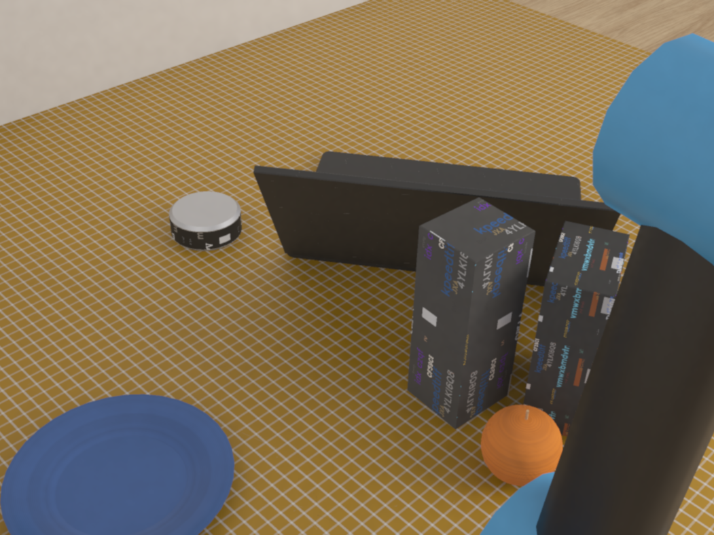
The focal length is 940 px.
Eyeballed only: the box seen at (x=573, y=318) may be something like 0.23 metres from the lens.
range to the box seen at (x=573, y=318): 0.81 metres
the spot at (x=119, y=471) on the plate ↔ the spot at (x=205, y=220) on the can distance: 0.36 metres
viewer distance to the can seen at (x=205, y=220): 1.11 metres
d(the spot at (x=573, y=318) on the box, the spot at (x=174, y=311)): 0.45 metres
